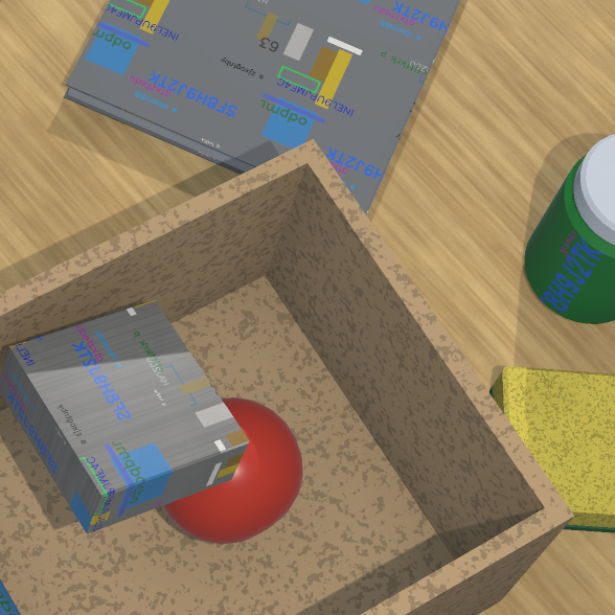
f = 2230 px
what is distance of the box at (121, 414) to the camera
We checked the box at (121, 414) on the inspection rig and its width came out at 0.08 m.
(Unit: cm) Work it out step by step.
Actual size ≈ 8.0 cm (given)
Edges: (42, 460), (198, 365)
Size in the image = √((198 − 42)² + (460 − 365)²) = 183 px
Distance from the camera = focal length × actual size / size in the image = 2230 × 8.0 / 183 = 97.5 cm
